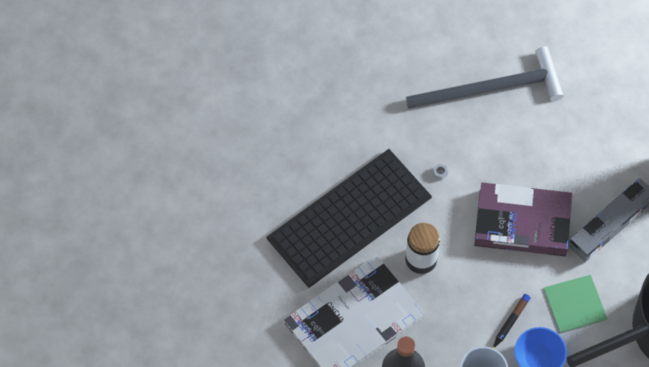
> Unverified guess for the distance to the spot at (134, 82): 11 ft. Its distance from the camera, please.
~13 ft
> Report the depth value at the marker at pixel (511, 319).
~12 ft
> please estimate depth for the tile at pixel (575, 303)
~12 ft
